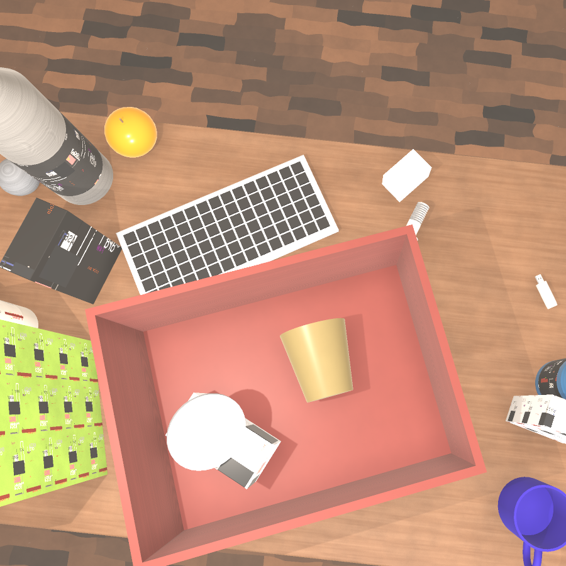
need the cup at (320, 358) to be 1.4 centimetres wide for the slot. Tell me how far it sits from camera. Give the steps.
Actual size ≈ 7.7 cm
Endpoints: (292, 367), (348, 352)
Size in pixels = √((348 − 292)² + (367 − 352)²) = 58 px
Focal length ≈ 600 px
Depth = focal length × actual size / size in pixels = 600 × 7.7 / 58 = 79.7 cm
